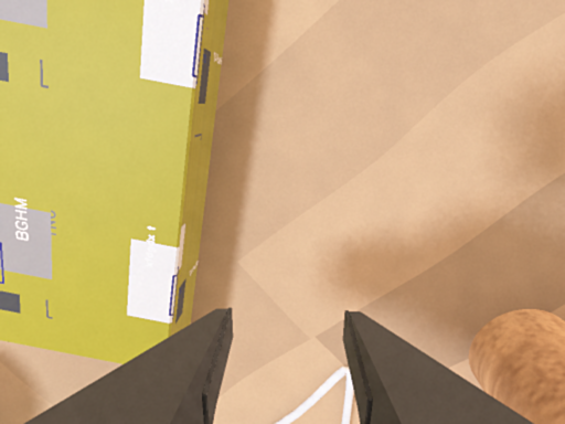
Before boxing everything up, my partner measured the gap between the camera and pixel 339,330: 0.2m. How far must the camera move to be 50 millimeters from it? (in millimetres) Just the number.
150
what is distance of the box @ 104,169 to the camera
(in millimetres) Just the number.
141
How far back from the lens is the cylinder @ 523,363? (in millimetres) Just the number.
162
